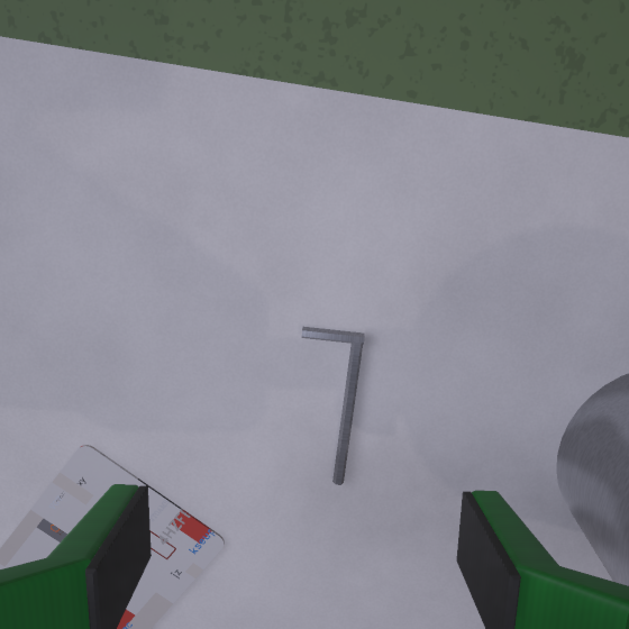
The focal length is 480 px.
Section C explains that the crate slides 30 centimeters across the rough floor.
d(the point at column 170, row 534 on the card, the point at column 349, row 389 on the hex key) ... 7 centimeters.
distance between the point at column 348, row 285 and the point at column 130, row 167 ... 7 centimeters.
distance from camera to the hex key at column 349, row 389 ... 14 centimeters.
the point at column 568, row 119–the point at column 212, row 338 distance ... 11 centimeters.
